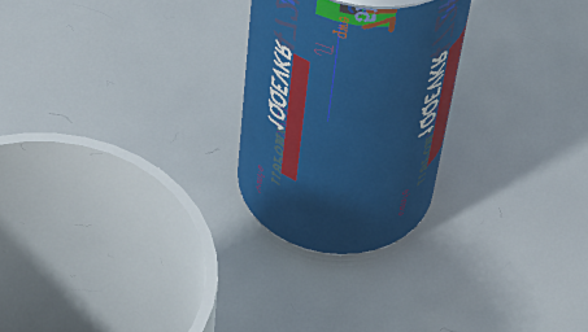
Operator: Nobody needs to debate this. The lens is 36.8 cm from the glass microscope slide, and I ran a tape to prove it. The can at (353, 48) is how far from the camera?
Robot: 56.6 cm.
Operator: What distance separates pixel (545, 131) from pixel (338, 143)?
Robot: 11.7 cm.
